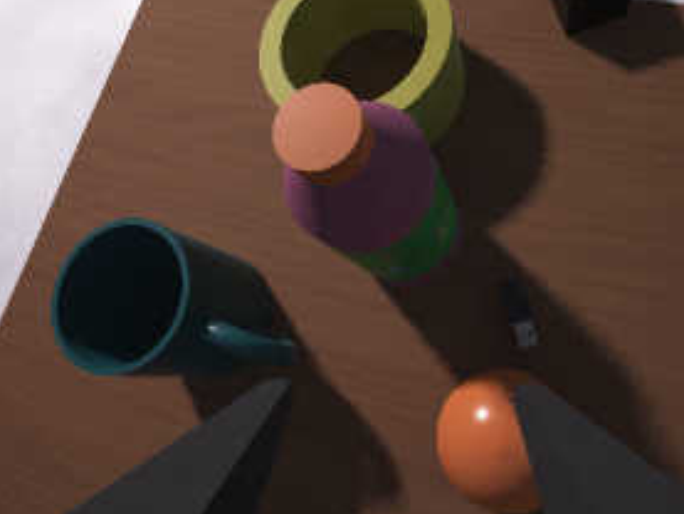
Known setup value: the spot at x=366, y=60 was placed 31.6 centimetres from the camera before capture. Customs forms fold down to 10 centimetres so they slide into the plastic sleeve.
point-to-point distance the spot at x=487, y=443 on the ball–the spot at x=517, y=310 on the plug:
7 centimetres
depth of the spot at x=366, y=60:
31.6 centimetres
